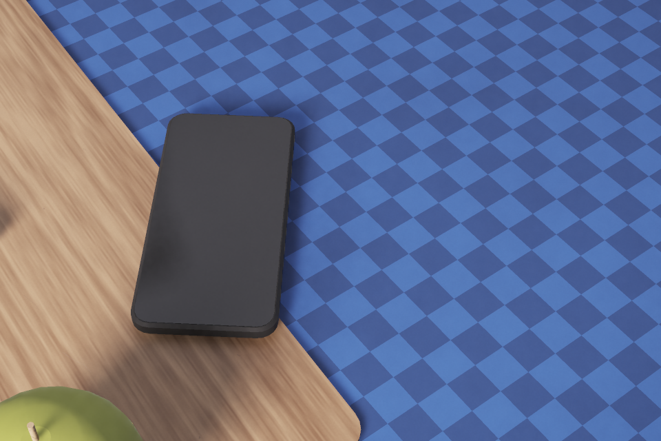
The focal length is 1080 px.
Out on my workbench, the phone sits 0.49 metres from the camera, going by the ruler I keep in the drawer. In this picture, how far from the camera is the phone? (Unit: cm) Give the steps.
Distance from the camera ≈ 49.0 cm (given)
There's nothing to calculate: the depth is 49.0 cm.
